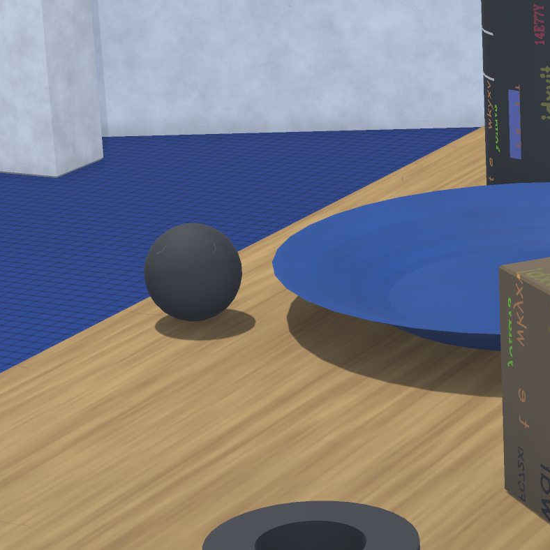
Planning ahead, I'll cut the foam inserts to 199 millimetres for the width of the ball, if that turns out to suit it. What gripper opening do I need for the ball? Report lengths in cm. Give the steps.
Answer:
Distance from the camera ≈ 87.4 cm
Opposite edges: (146, 287), (238, 256)
Span in pixels = √((238 - 146)² + (287 - 256)²) = 97 px
Focal length ≈ 2180 px
Physical span = distance from the camera · span in pixels / focal length = 87.4 · 97 / 2180 = 3.9 cm
